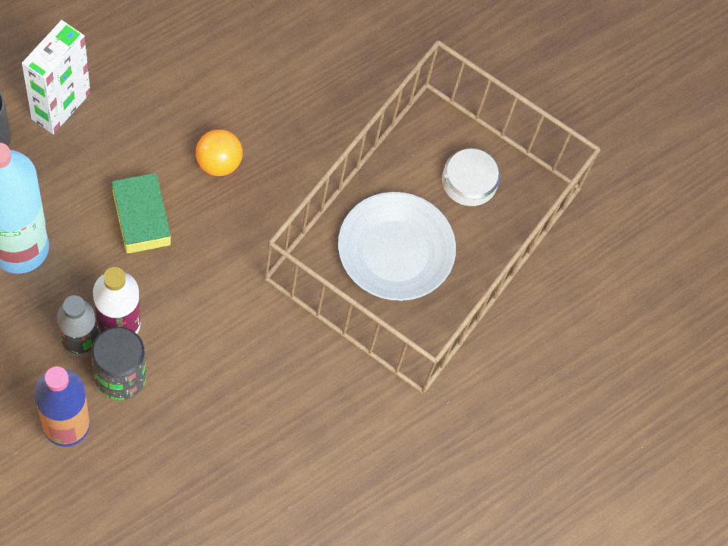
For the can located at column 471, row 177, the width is 8 cm.
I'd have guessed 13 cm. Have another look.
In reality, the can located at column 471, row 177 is 8 cm wide.
